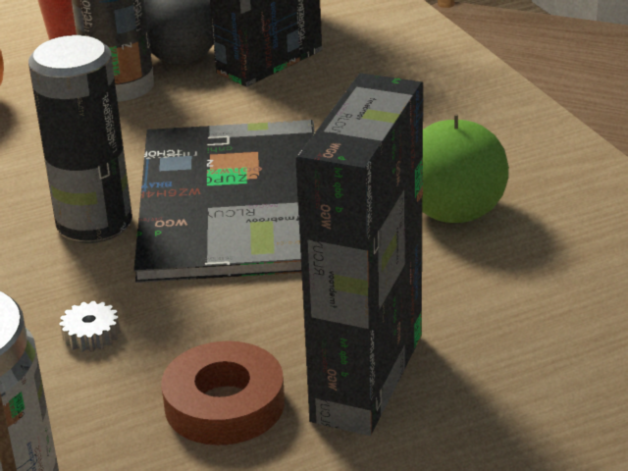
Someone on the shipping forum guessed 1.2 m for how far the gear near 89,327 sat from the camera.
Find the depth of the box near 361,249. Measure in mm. 725 mm
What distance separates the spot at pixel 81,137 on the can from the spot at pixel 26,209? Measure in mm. 114 mm
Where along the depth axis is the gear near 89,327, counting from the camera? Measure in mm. 869 mm
